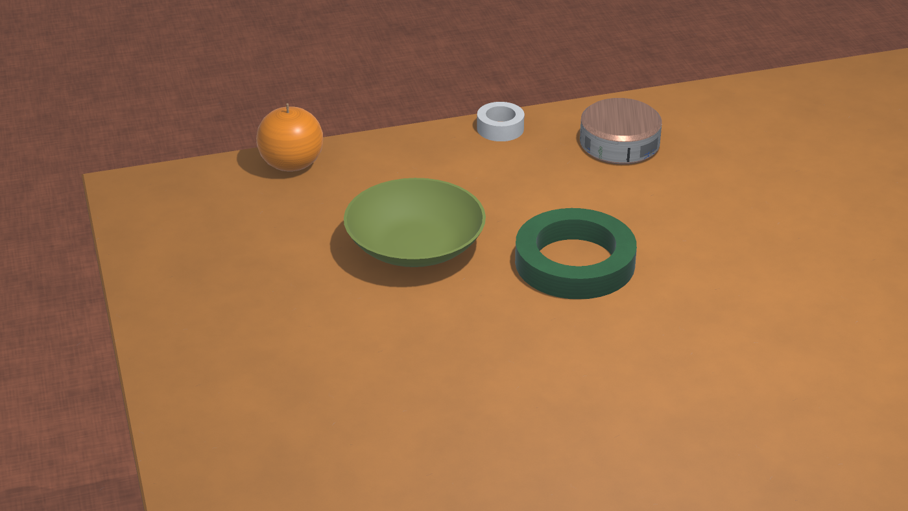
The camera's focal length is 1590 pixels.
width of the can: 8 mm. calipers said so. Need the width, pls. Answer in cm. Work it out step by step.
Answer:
8 mm can't be right, so I'll go by the picture.
Distance ≈ 165.8 cm
Endpoints: (581, 128), (660, 133)
Span in pixels = √((660 - 581)² + (133 - 128)²) = 79 px
Actual span = distance × span in pixels / focal length = 165.8 × 79 / 1590 = 8.2 cm
